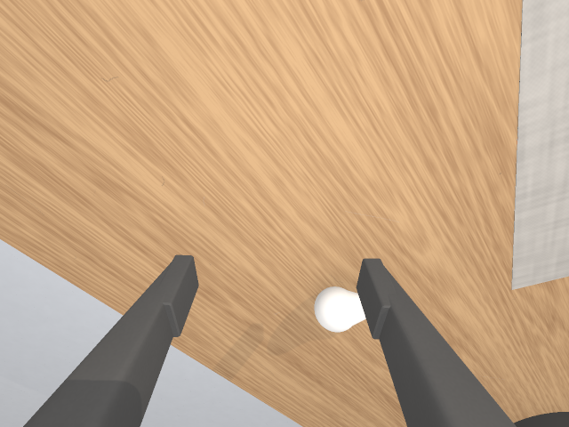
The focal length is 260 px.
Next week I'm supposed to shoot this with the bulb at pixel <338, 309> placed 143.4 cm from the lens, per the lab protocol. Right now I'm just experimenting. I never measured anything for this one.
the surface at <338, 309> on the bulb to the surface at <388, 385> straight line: 13.2 cm
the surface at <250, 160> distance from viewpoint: 12.2 cm
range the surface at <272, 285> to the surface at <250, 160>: 8 cm
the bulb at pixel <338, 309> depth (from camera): 14.2 cm
